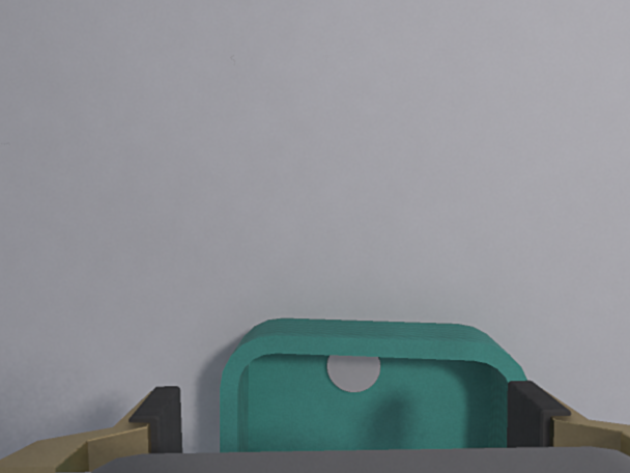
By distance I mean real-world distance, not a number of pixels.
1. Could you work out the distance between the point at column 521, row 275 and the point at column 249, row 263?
Approximately 115 millimetres.
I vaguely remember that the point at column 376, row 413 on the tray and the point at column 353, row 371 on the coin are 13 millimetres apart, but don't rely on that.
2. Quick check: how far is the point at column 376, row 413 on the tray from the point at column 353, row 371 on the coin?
Roughly 22 millimetres.
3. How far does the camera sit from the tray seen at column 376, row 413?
It's about 201 millimetres away.
